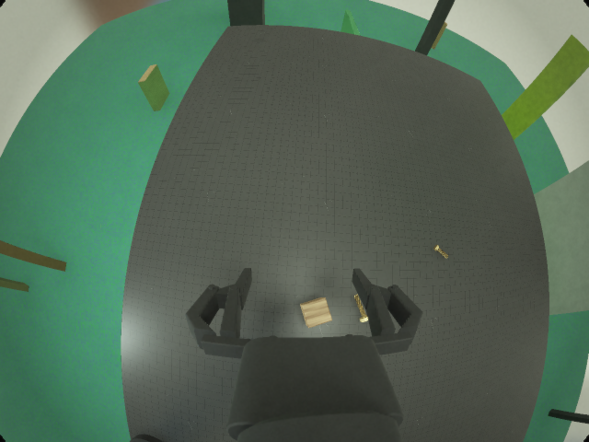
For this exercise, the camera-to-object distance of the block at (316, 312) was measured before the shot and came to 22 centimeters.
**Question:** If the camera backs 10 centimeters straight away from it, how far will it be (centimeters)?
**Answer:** 32

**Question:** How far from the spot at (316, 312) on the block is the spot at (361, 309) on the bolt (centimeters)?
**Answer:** 5.8

